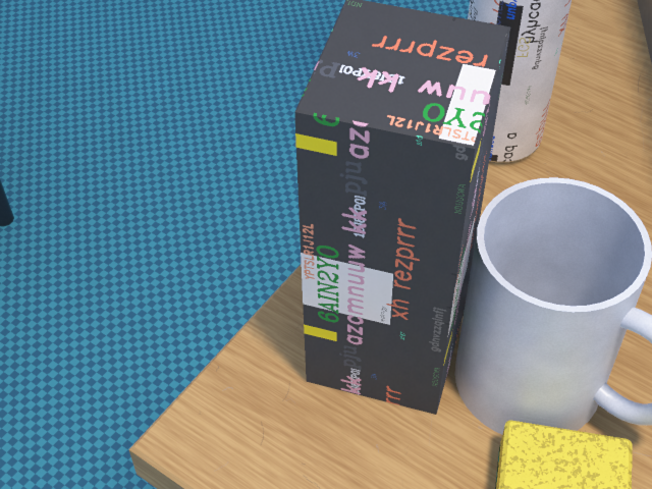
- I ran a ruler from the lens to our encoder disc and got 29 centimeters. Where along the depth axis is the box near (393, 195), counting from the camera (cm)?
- About 40.7 centimeters
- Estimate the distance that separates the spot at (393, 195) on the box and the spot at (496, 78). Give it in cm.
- About 5.9 centimeters
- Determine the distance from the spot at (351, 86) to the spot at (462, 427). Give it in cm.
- About 20.1 centimeters
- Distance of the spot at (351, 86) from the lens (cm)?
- About 39.6 centimeters
